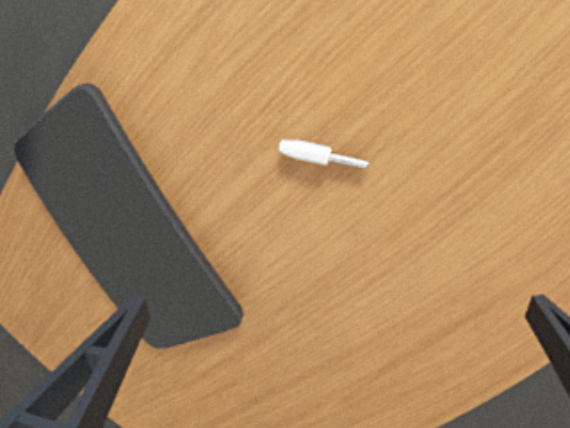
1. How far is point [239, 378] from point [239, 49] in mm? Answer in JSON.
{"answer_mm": 205}
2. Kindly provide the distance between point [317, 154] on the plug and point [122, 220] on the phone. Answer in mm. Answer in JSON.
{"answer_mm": 111}
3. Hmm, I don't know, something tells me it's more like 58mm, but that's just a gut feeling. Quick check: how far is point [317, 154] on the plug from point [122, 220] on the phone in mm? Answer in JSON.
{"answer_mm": 111}
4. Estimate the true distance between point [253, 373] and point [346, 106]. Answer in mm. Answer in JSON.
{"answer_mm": 180}
